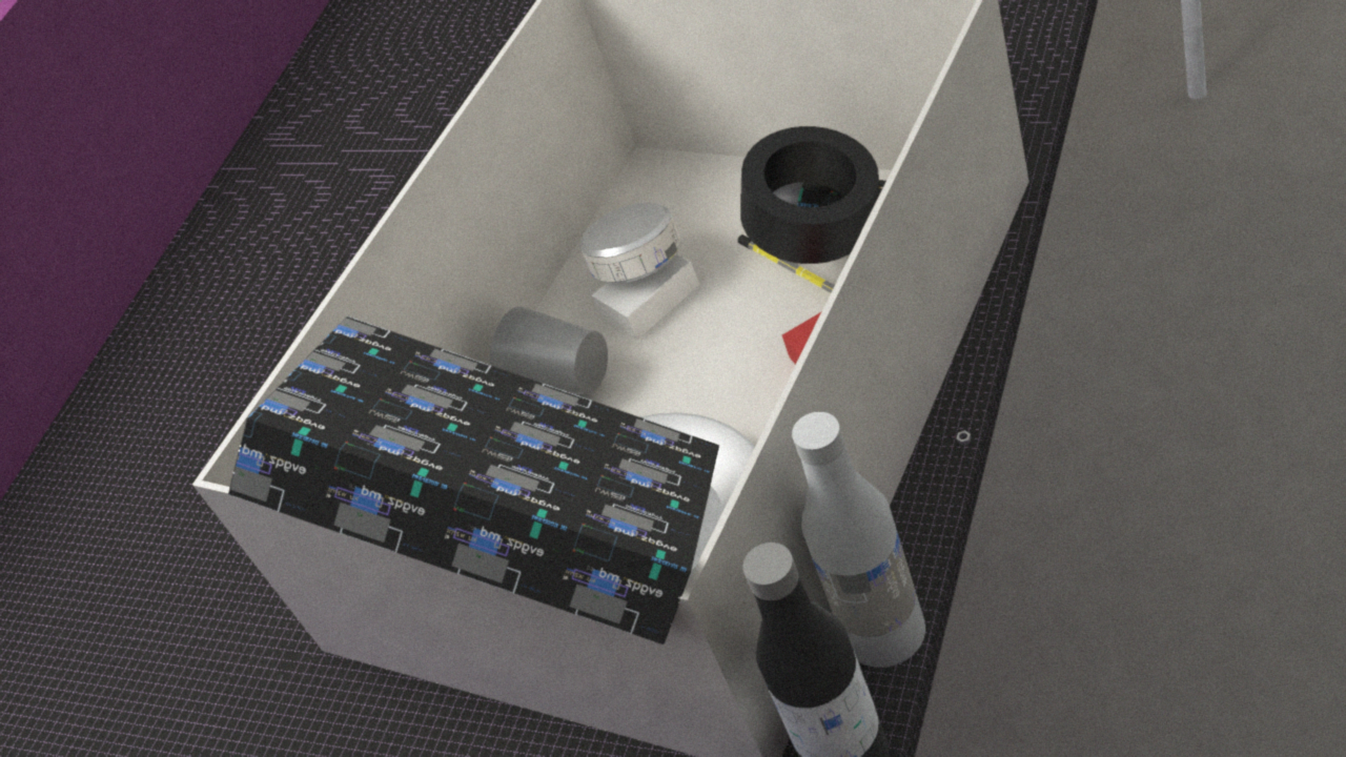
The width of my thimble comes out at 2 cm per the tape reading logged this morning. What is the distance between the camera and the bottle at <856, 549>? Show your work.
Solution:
True size ≈ 5.8 cm
Edge pixels: (810, 553), (894, 525)
Size in the image = sqrt((894 - 810)^2 + (553 - 525)^2) = 89 px
Focal length ≈ 1700 px
Distance from the camera = focal length * true size / size in the image = 1700 * 5.8 / 89 = 110.8 cm
